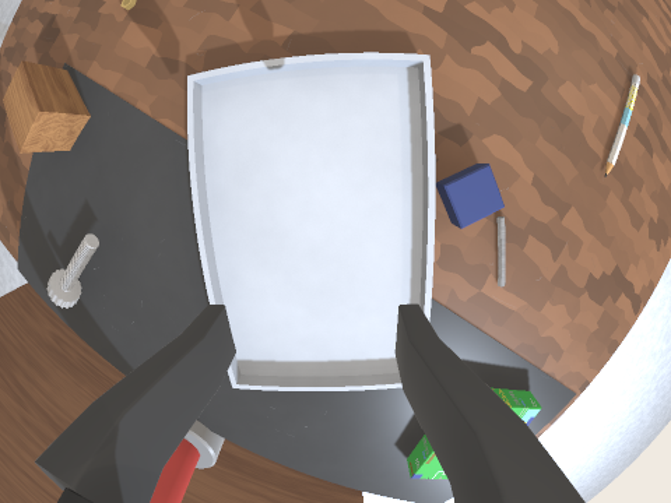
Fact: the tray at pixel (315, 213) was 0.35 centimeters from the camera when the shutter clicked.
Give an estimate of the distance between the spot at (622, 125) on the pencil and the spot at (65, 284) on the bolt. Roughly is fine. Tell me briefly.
Estimated: 54 centimeters.

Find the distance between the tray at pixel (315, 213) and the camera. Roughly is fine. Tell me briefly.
About 20 centimeters, going by the photo. Is 0.35 centimeters a typo?

